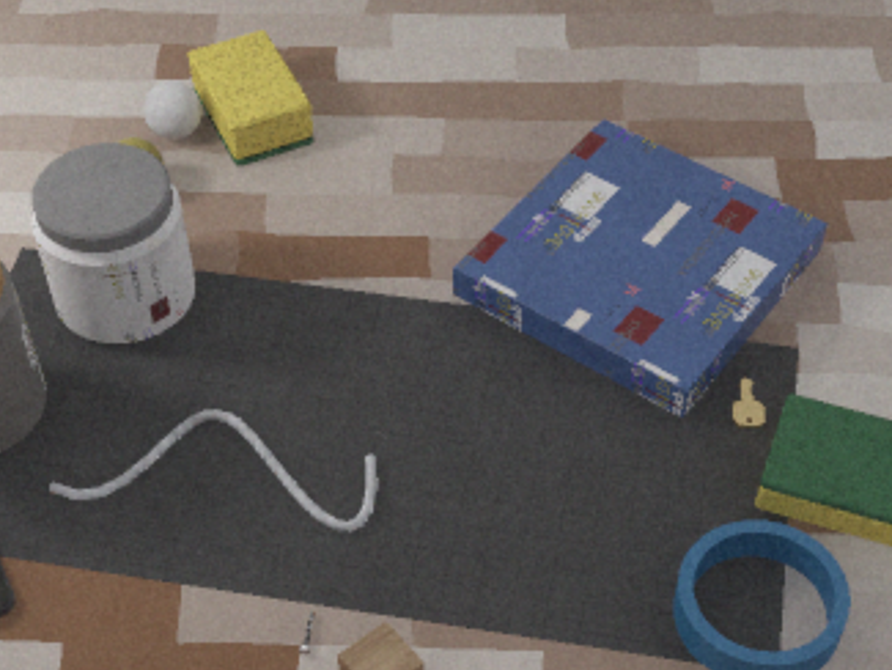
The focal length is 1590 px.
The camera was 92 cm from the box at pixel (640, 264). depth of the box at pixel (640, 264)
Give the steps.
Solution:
Distance from the camera ≈ 92.0 cm (from the question)
So the depth is 92.0 cm.
